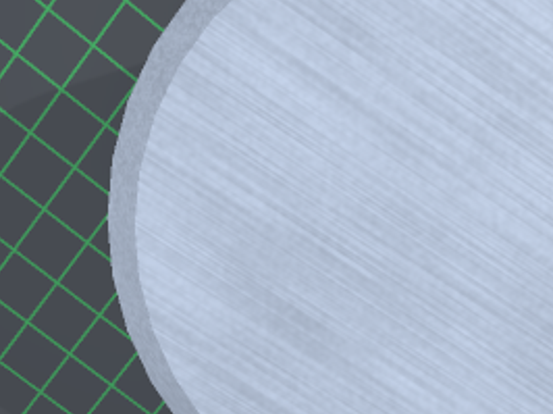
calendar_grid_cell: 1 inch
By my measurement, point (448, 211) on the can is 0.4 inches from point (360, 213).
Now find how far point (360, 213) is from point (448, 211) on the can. 0.4 inches.
